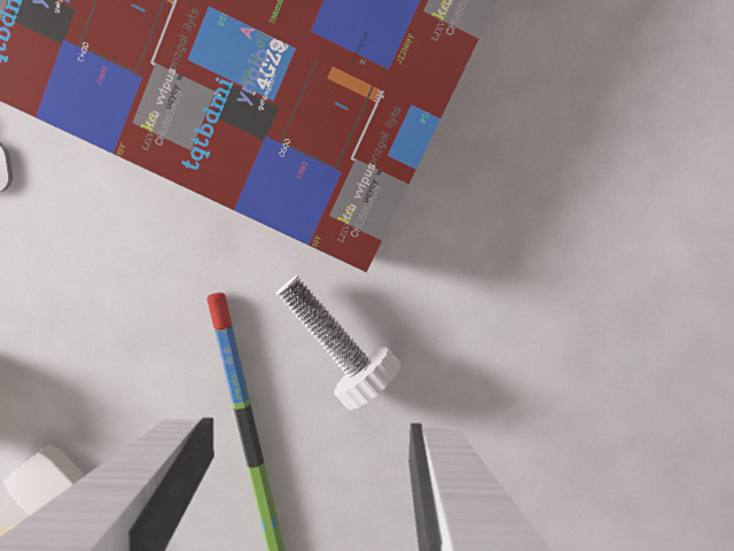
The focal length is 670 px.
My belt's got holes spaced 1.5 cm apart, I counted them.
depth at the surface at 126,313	28.7 cm
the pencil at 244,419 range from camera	28.7 cm
